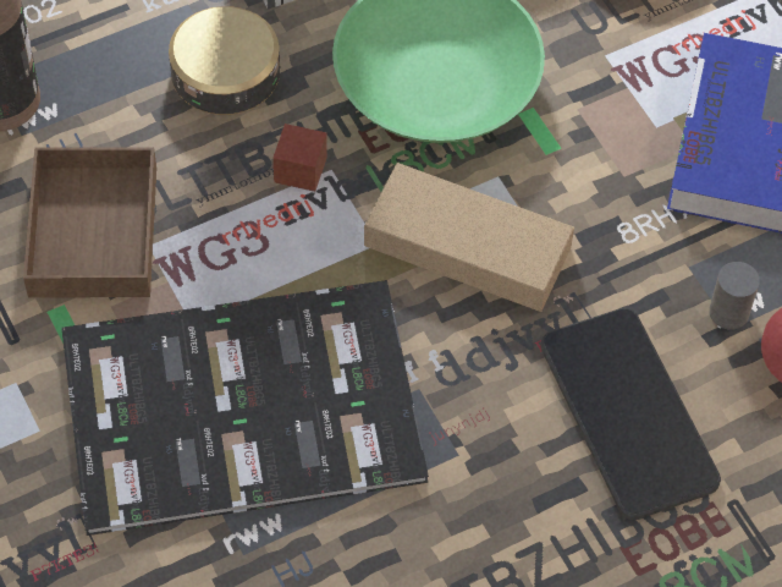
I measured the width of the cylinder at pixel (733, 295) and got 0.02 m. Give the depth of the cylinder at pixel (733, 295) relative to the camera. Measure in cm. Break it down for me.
True size = 2.0 cm (your figure)
Endpoints: (714, 289), (753, 301)
Size in pixels = sqrt((753 - 714)**2 + (301 - 289)**2) = 41 px
Focal length ~ 2140 px
Depth = focal length * true size / size in pixels = 2140 * 2.0 / 41 = 104.4 cm
